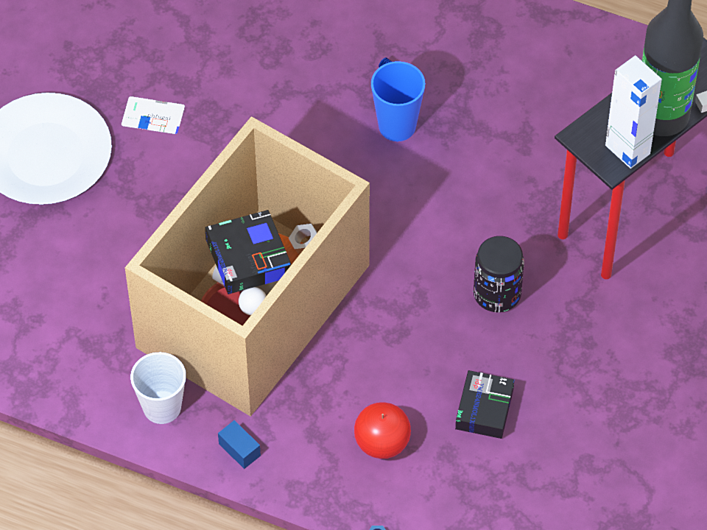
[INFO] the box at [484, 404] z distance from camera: 3.98 meters
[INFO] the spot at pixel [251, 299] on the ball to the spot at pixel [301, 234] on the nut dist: 0.17 meters
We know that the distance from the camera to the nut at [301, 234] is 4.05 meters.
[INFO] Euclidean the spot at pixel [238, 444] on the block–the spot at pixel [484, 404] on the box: 0.35 meters
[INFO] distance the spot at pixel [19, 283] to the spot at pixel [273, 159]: 0.42 meters
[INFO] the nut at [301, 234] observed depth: 4.05 meters
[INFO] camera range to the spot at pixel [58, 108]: 4.26 meters
